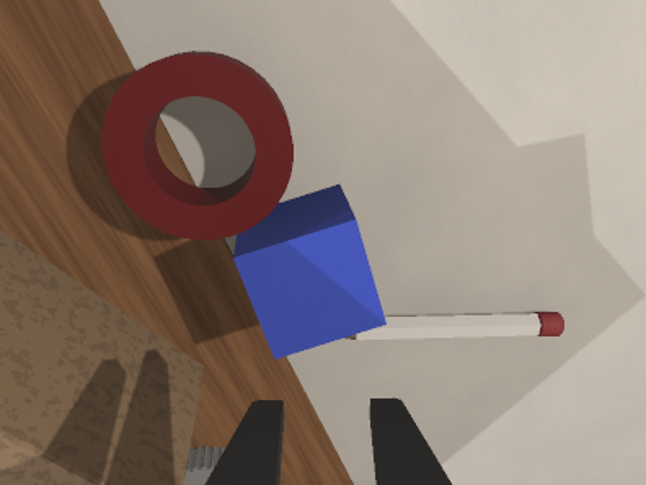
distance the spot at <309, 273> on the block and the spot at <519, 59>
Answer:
100 mm
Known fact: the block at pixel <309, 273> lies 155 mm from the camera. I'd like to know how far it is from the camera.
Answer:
155 mm
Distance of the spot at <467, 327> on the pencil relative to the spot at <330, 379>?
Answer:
59 mm
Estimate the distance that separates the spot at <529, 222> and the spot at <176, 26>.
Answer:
139 mm
